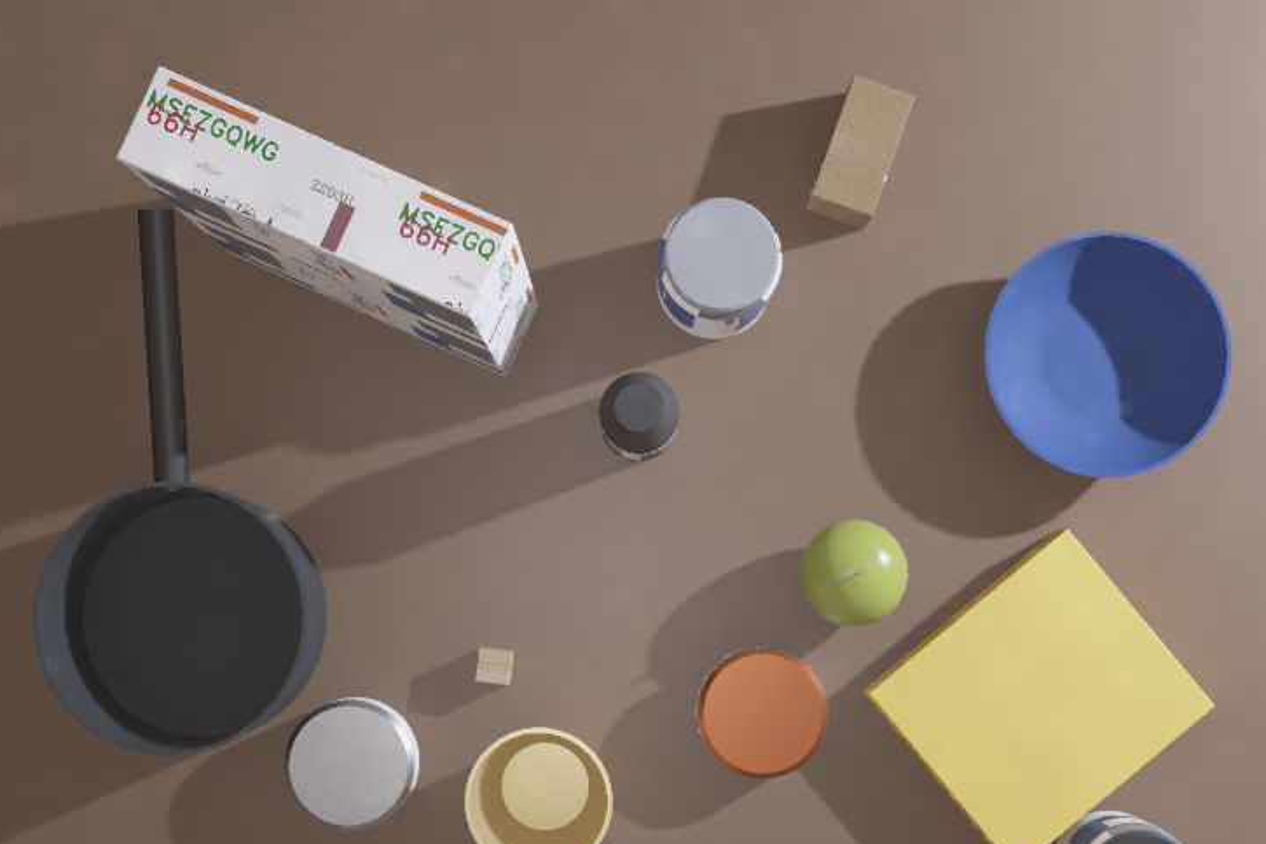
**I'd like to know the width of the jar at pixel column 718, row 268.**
roughly 7.4cm

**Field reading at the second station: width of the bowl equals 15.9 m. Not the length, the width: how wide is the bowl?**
Roughly 15.9cm. The 15.9 m figure must have the wrong number or unit.

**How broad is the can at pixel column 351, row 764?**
roughly 8.7cm

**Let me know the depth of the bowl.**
roughly 129.6cm

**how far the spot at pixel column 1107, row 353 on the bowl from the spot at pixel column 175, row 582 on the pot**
roughly 63.9cm

